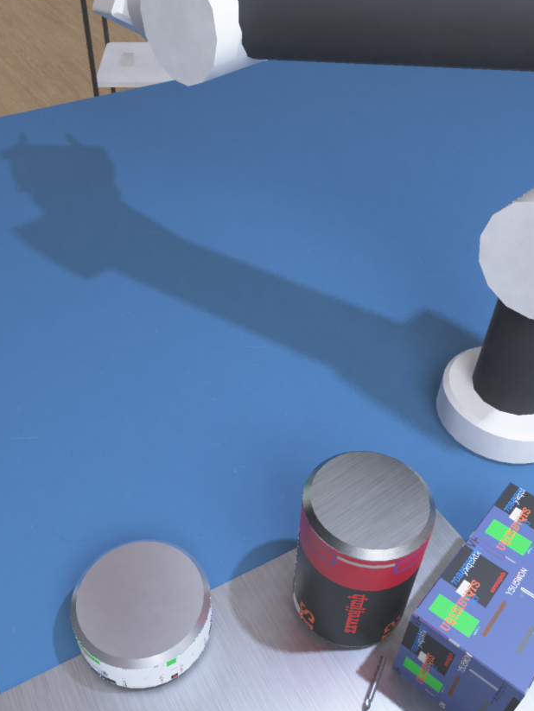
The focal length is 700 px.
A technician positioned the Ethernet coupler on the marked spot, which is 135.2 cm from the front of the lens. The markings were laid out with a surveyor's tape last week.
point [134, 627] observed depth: 40.3 cm
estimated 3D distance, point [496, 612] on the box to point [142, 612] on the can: 20.2 cm
